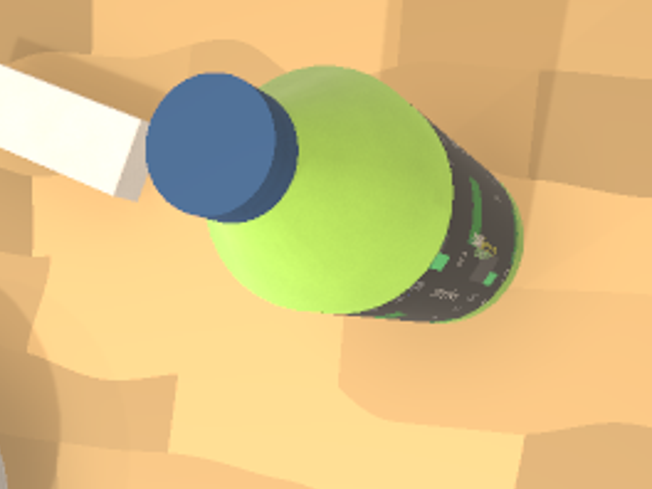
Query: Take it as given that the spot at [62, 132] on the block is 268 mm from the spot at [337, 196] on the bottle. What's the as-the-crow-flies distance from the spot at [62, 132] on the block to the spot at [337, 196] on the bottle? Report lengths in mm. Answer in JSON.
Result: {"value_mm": 268}
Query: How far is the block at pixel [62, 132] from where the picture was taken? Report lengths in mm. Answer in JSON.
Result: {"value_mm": 493}
